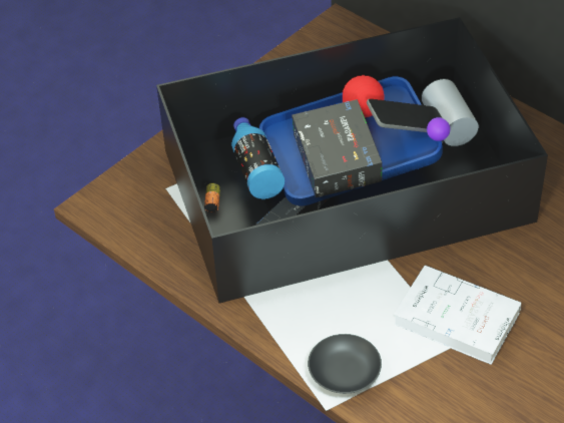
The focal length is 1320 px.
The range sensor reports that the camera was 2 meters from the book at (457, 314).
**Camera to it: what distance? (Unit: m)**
2 meters.

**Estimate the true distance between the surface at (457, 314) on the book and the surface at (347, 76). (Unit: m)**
0.52 meters.

